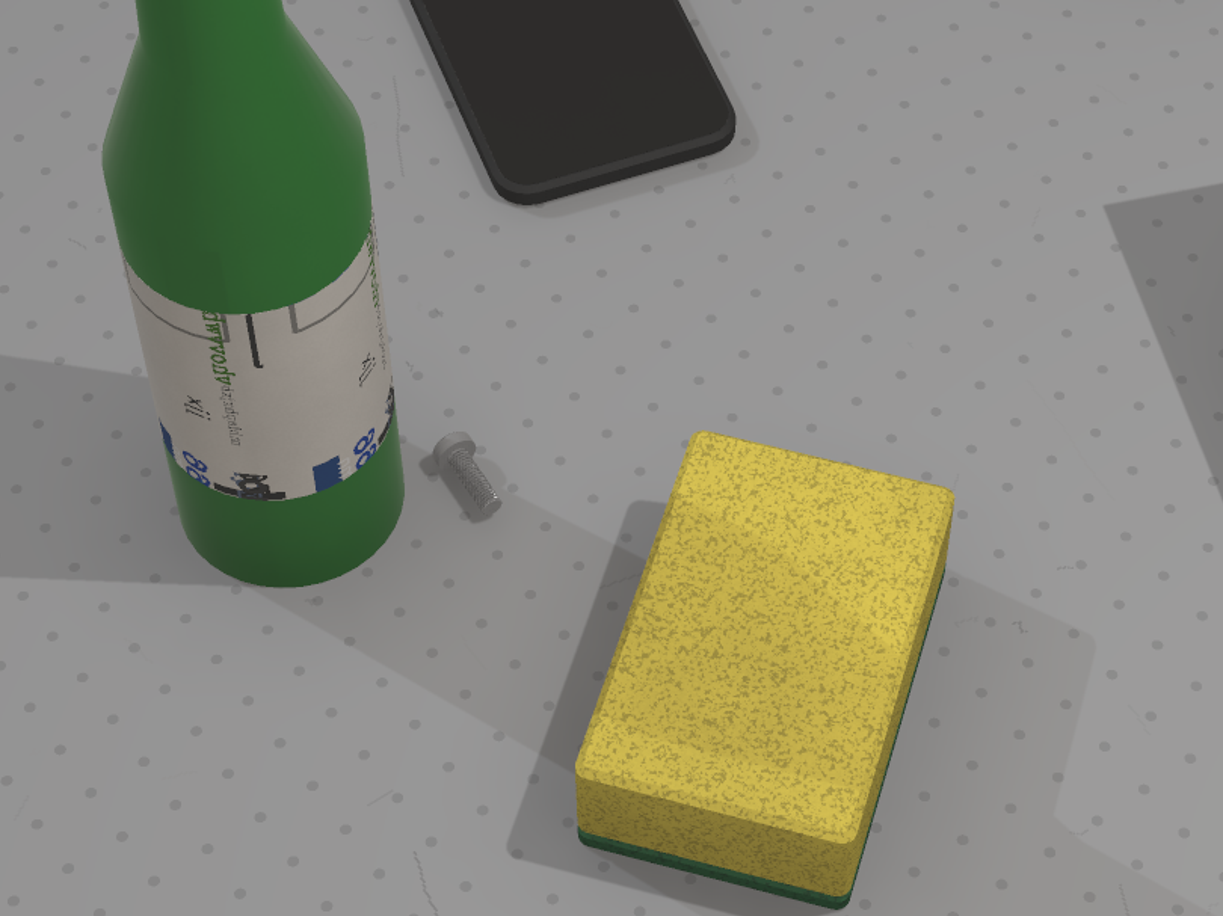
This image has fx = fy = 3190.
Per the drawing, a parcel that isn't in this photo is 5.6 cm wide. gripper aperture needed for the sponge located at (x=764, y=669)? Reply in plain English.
Probably around 7.1 cm.
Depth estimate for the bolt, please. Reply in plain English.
Maybe 84.1 cm.
